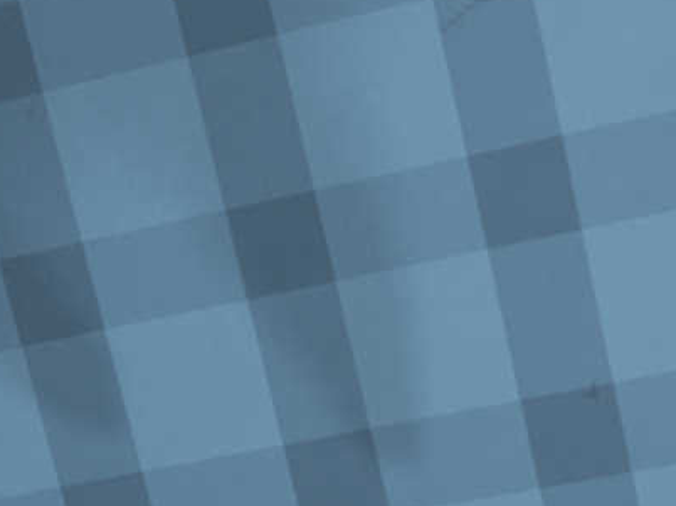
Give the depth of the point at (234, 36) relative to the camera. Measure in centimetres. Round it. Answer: 15cm.
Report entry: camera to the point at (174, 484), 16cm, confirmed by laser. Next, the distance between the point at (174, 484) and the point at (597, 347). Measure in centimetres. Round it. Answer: 6cm.
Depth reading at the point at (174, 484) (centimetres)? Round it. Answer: 16cm.
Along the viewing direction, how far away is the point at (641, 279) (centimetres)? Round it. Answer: 14cm.
